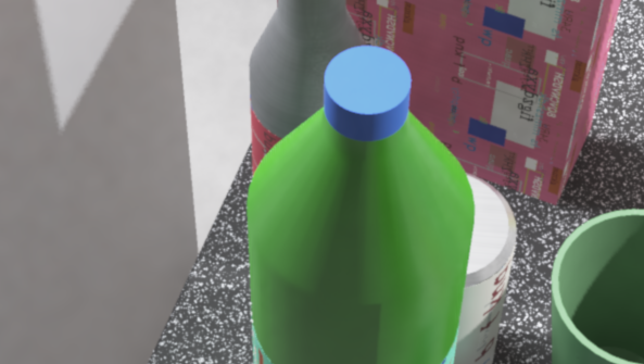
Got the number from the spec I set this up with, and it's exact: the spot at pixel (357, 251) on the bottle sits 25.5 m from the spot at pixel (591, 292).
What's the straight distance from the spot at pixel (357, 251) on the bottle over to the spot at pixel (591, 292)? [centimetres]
That 25.5 m doesn't fit this picture. I'd estimate 25.5 centimetres.
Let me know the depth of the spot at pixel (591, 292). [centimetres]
84 centimetres
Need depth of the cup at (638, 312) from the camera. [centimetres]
85.4 centimetres
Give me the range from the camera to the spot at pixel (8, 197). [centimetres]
110.3 centimetres
